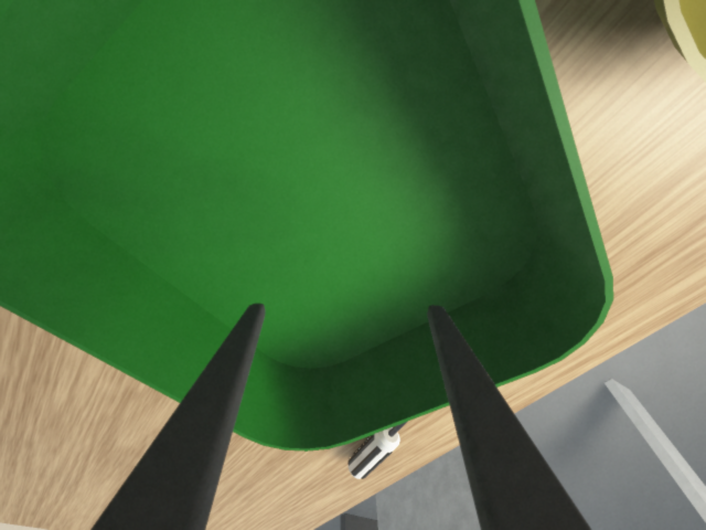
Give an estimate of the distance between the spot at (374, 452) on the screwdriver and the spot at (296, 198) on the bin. Roughly 22.2 centimeters.
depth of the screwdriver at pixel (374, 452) Roughly 27.4 centimeters.
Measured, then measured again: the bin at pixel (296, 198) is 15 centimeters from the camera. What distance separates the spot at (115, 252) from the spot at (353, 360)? Roughly 14.2 centimeters.
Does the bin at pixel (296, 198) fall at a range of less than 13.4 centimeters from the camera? No.
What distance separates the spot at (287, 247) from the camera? Roughly 16.5 centimeters.
